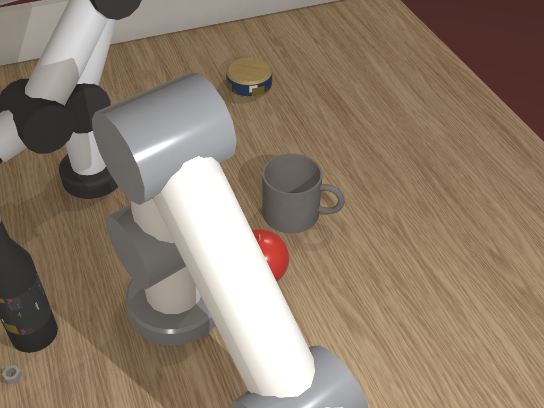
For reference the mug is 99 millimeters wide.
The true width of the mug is 99 millimeters.
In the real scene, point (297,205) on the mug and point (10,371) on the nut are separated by 421 millimeters, point to point.
